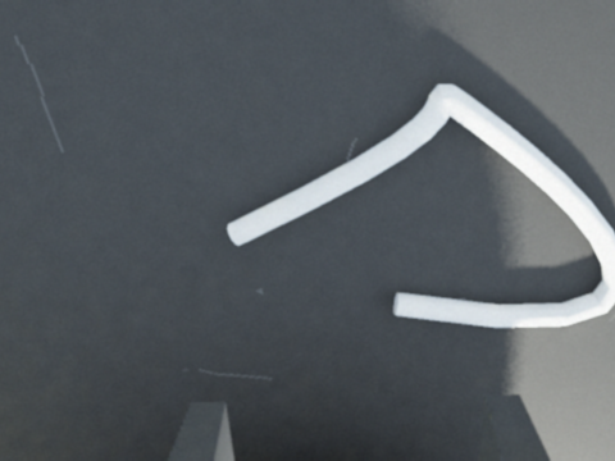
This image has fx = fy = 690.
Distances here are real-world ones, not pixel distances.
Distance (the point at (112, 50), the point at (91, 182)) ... 4 cm.
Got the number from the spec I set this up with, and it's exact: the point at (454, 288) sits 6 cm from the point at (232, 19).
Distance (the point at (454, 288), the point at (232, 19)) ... 6 cm.
